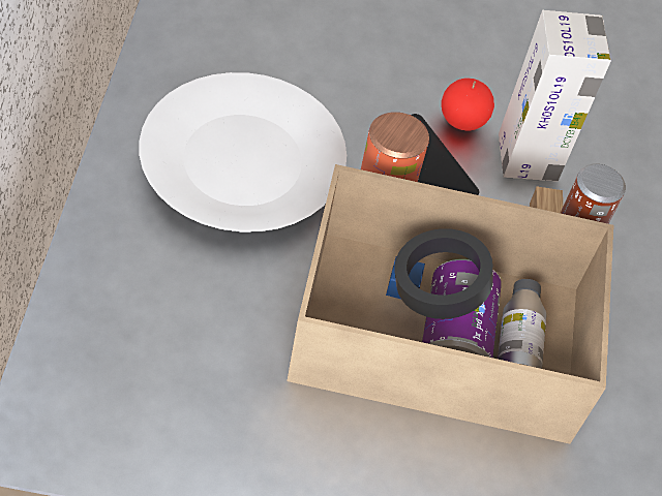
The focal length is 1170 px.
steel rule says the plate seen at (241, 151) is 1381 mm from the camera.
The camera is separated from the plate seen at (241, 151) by 1381 mm.
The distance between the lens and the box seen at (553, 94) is 1292 mm.
